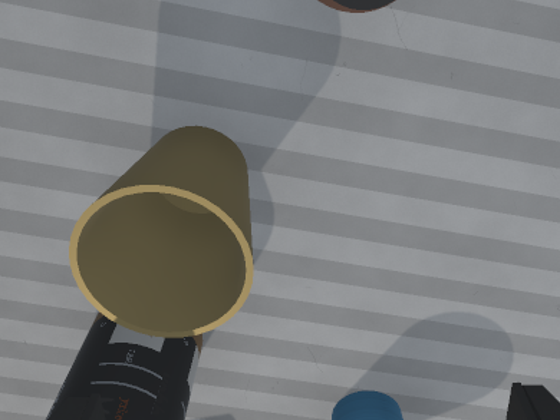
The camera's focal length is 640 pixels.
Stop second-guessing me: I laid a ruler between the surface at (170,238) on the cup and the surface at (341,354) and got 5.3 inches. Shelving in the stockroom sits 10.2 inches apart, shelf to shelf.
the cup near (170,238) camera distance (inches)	12.5
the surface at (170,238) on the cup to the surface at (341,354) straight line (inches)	5.3
